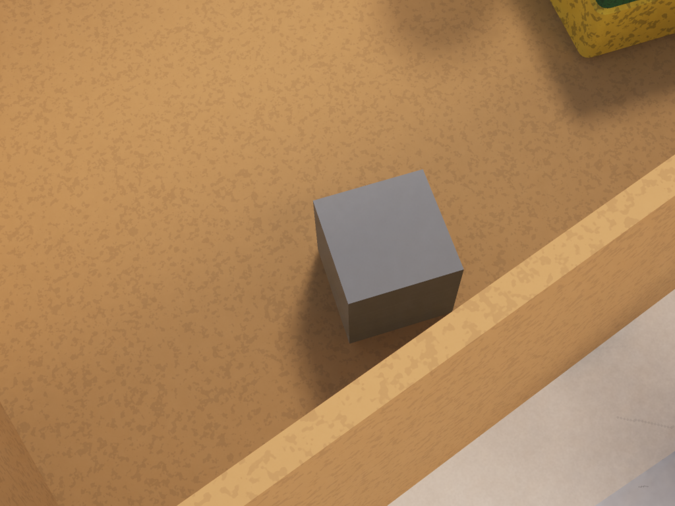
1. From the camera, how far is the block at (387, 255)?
23.5 centimetres.
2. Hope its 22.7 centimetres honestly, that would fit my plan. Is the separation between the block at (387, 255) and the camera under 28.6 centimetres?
Yes.
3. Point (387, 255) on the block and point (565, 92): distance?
10.3 centimetres.
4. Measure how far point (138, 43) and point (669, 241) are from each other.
20 centimetres.
